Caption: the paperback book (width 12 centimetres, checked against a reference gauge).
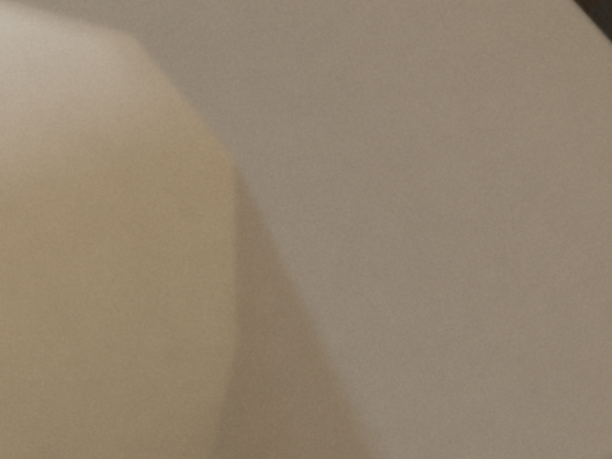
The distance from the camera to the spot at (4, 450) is 18.9 centimetres.
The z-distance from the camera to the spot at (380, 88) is 20.8 centimetres.
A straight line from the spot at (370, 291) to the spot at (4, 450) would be 2.8 centimetres long.
